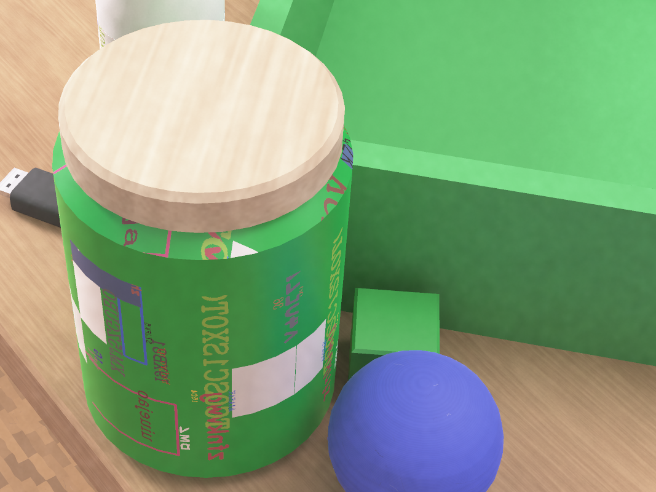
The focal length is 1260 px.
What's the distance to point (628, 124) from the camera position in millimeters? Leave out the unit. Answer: 565
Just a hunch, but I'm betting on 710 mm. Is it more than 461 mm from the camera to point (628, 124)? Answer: yes
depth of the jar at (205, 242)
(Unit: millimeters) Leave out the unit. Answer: 344
